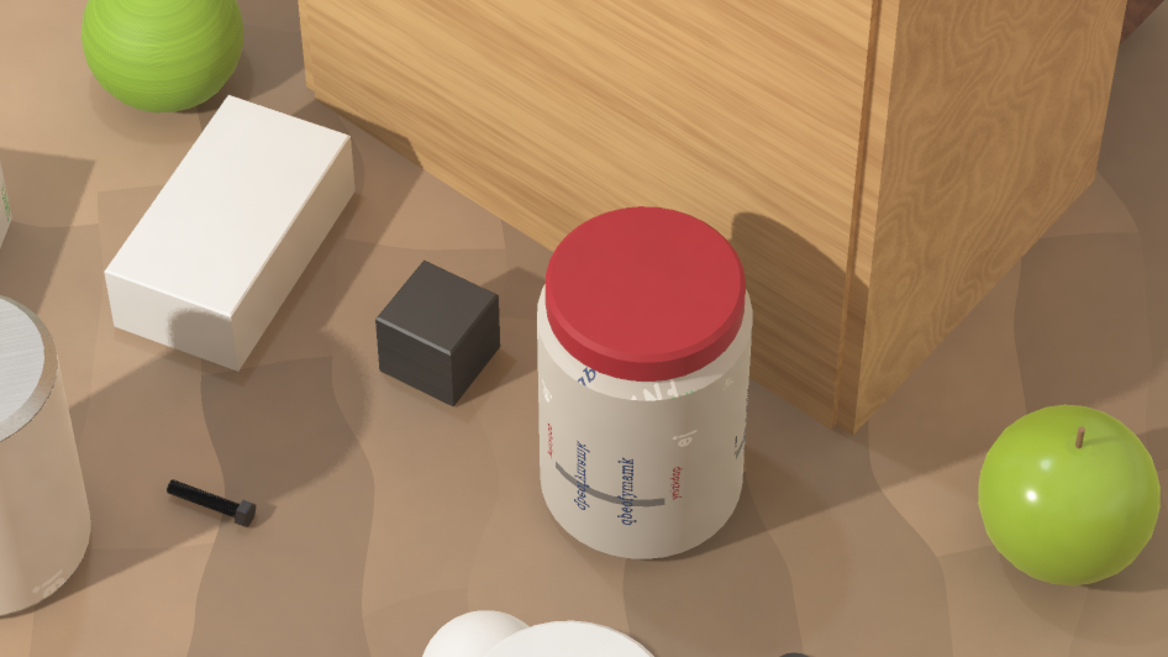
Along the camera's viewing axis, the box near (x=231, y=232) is 124 centimetres out.
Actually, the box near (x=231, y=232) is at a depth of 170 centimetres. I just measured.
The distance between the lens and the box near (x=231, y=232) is 170 centimetres.
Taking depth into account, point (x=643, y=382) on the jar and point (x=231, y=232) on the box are 30 centimetres apart.
